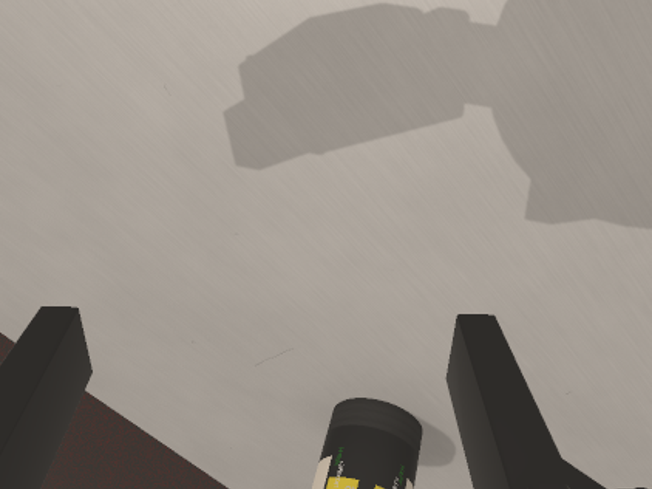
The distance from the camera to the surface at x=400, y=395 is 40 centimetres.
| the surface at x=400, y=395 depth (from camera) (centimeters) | 40 |
